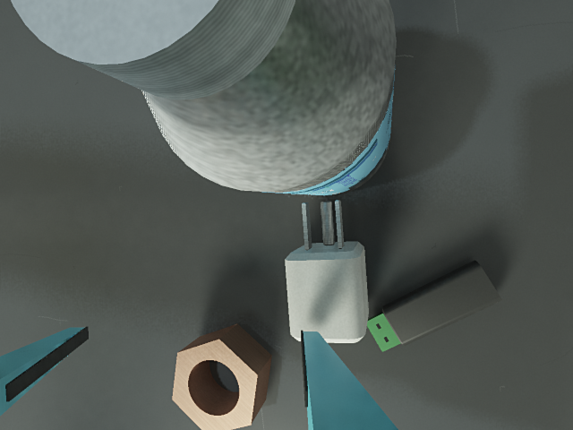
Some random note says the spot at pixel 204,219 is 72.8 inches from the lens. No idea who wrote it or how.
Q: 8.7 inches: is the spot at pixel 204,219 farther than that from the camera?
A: No
